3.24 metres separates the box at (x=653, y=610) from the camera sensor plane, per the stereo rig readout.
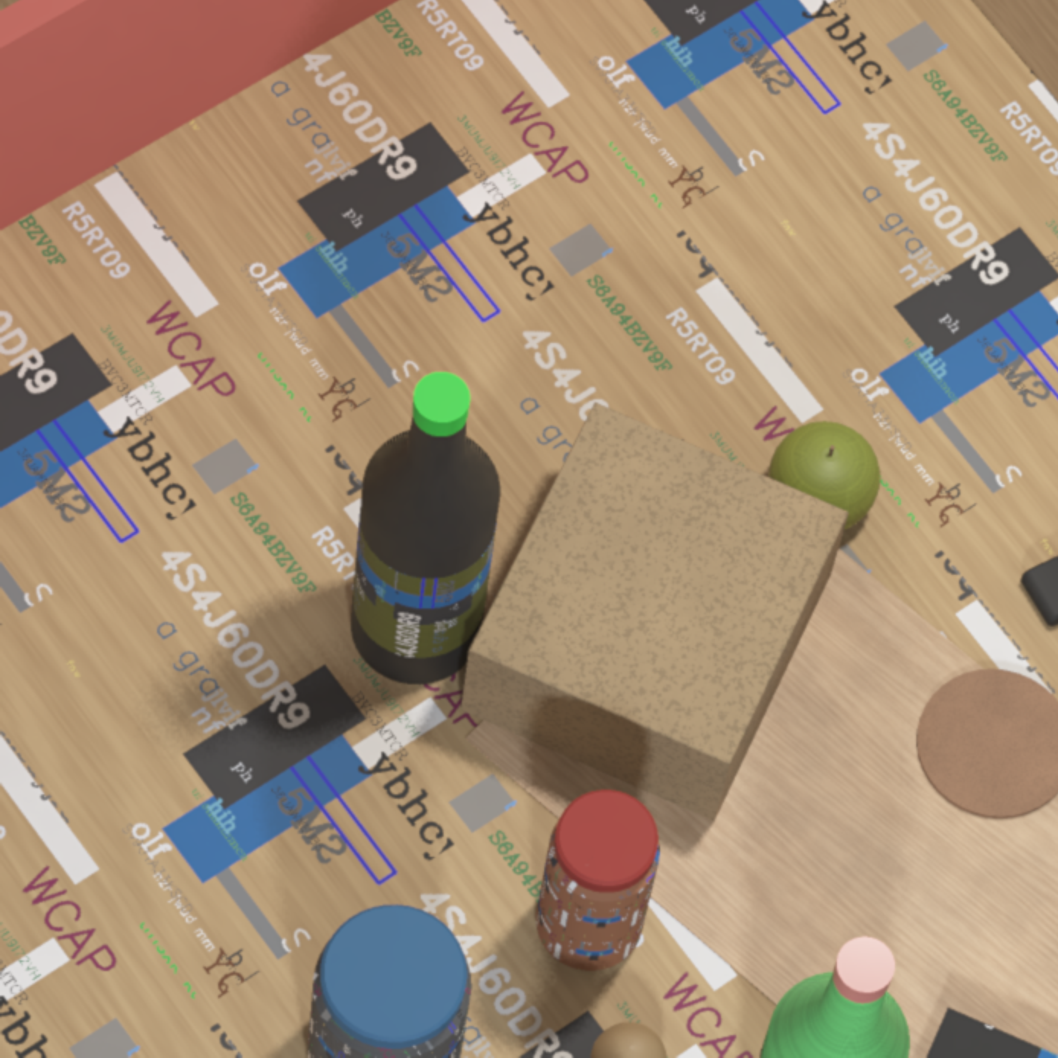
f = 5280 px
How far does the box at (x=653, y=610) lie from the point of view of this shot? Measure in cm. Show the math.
Distance ≈ 324.0 cm (given)
Answer: 324.0 cm
